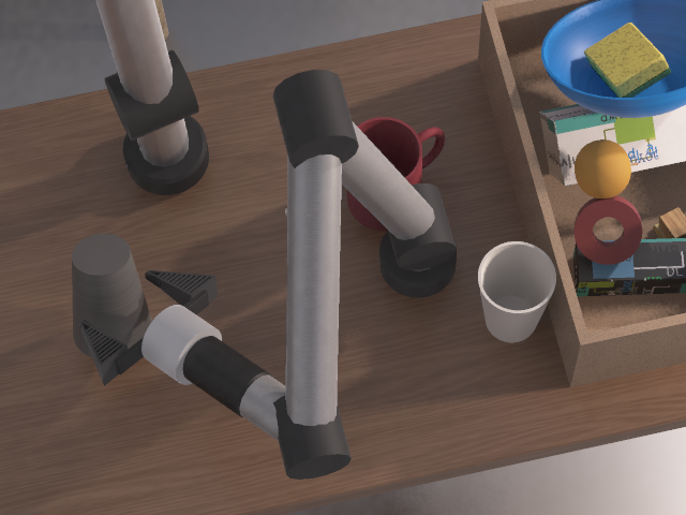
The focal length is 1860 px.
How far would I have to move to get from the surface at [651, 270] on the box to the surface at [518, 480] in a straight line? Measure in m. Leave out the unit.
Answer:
0.73
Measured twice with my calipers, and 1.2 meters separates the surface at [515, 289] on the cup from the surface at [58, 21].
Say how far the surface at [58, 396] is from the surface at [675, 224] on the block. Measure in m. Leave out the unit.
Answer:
0.66
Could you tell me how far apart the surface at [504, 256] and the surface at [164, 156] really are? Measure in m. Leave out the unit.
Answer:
0.38
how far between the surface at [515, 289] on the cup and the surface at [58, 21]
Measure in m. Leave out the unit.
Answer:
1.2
